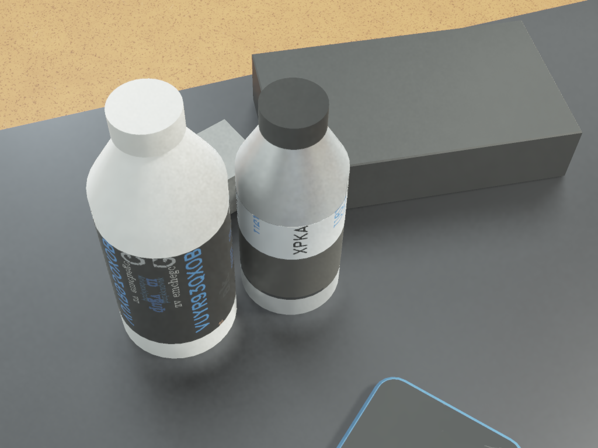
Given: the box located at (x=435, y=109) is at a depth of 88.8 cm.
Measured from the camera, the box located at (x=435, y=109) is 88.8 cm away.
